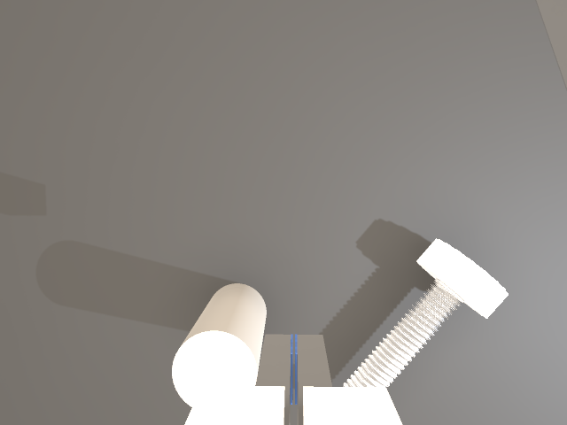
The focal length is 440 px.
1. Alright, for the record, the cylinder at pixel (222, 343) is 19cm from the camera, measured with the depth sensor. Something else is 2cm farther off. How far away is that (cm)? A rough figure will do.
21cm
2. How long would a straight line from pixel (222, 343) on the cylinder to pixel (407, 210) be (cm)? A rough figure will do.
15cm
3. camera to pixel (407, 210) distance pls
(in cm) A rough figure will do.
27cm
